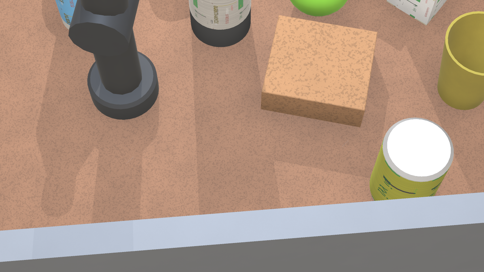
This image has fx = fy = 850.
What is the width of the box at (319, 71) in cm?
12.1 cm
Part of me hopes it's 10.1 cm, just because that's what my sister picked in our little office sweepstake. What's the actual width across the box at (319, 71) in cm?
12.1 cm
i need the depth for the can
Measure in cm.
88.1 cm
